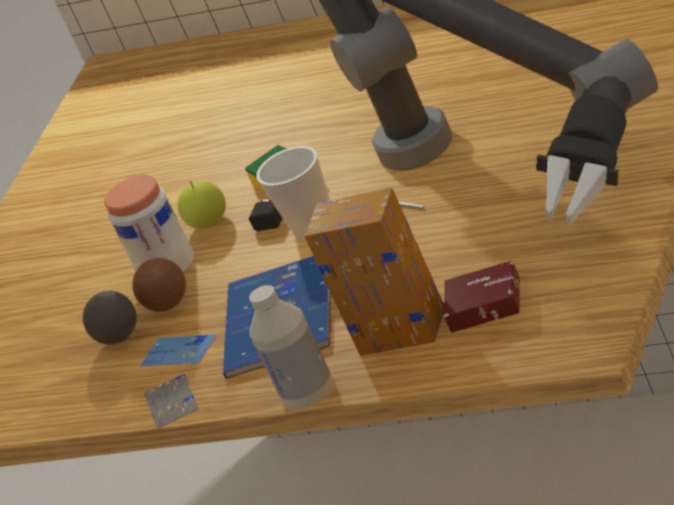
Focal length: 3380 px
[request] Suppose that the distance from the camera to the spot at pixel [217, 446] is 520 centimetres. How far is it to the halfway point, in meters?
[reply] 2.6 meters
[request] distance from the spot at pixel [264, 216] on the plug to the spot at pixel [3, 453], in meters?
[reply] 0.45 meters
